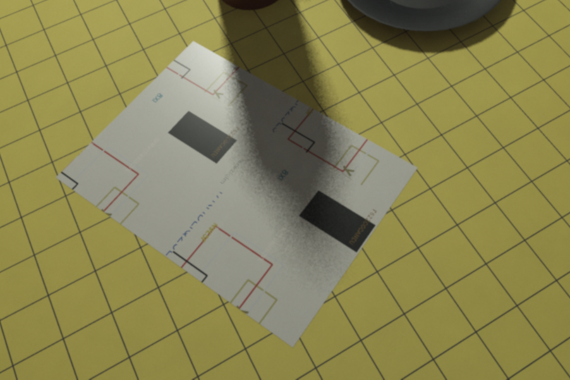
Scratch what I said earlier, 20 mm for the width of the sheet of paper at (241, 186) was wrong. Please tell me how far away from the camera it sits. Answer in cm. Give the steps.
Physical span ≈ 20.8 cm
Edge pixels: (174, 262), (290, 96)
Span in pixels = √((290 - 174)² + (262 - 96)²) = 203 px
Focal length ≈ 670 px
Distance from the camera = focal length × physical span / span in pixels = 670 × 20.8 / 203 = 68.7 cm
